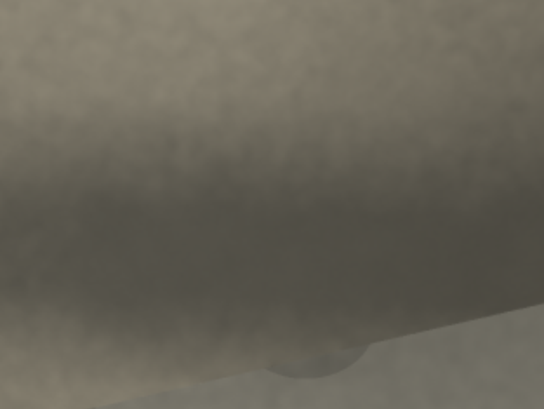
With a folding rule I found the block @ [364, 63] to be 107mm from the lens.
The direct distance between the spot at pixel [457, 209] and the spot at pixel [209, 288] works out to 26mm.
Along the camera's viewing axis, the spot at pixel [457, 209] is 115mm out.
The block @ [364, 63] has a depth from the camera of 107mm.
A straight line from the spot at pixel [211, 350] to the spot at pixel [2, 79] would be 36mm long.
